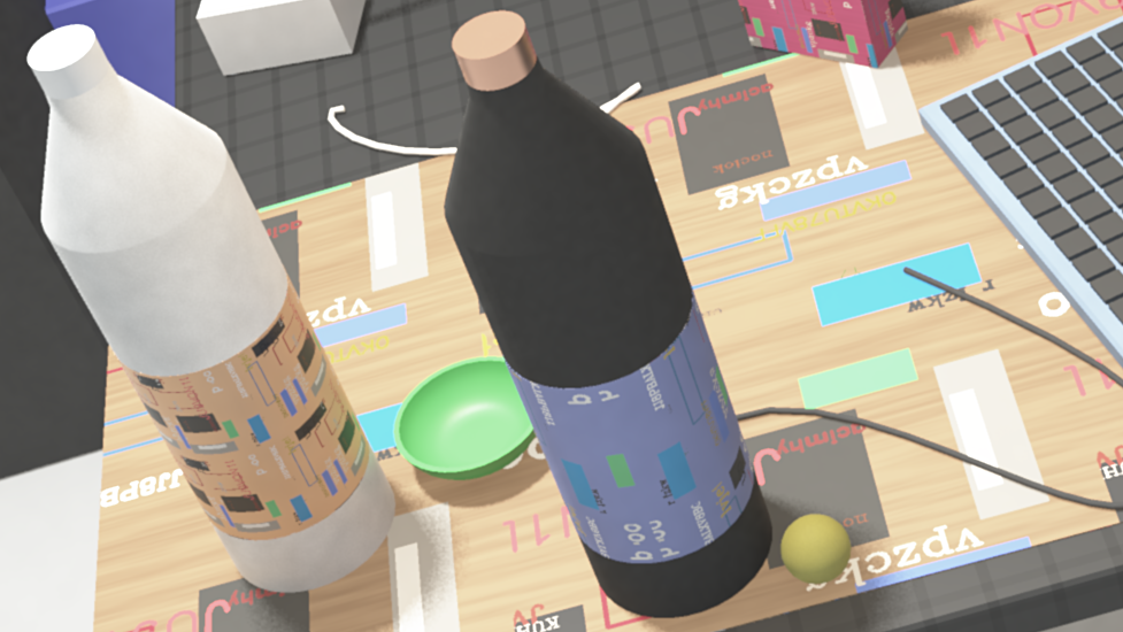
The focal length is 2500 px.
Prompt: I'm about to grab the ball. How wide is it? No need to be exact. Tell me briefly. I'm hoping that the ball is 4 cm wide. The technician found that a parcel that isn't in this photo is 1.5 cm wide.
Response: About 3 cm across.

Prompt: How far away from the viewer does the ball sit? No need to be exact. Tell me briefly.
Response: Depth: 113 cm.

